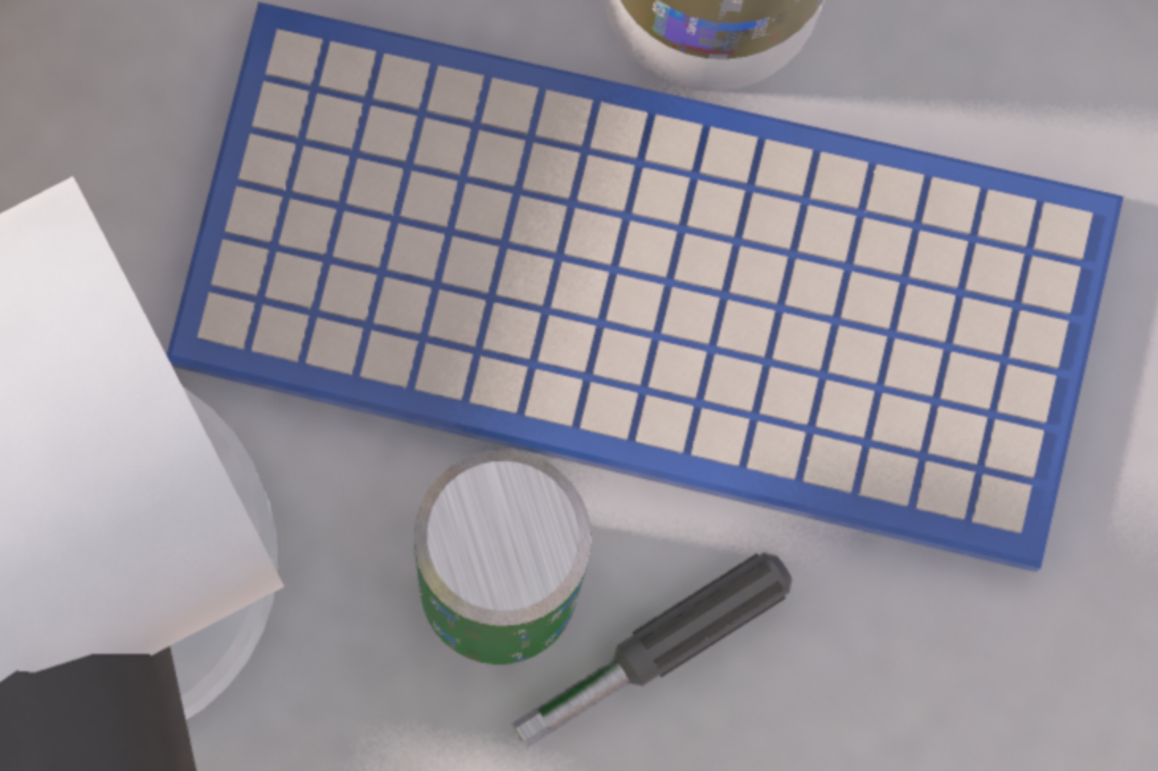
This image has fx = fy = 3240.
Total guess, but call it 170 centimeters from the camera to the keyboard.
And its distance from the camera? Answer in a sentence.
The depth of the keyboard is 109.2 centimeters.

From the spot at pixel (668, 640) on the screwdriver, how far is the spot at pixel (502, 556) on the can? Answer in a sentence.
From the spot at pixel (668, 640) on the screwdriver to the spot at pixel (502, 556) on the can it is 13.1 centimeters.

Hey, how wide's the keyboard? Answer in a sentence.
The width across the keyboard works out to 13.1 centimeters.

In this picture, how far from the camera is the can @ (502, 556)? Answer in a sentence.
In camera coordinates, the can @ (502, 556) has a depth of 96.5 centimeters.

